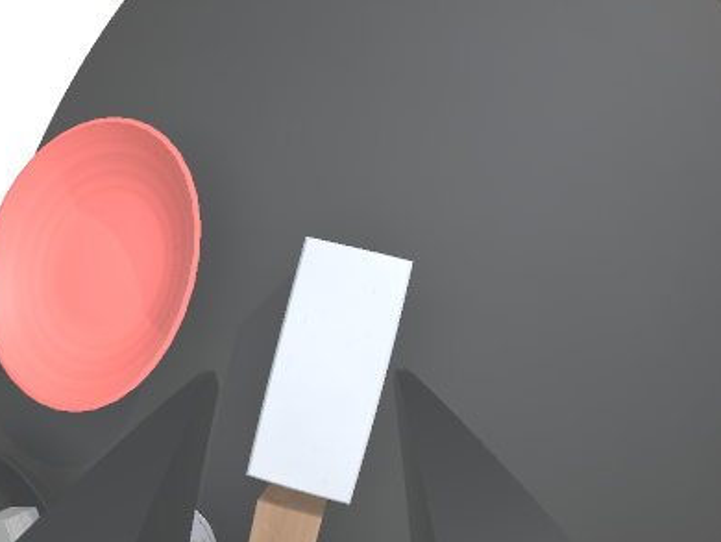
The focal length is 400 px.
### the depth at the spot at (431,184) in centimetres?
21.4

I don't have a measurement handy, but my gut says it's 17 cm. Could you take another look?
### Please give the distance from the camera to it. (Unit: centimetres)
21.4

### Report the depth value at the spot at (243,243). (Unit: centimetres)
20.9

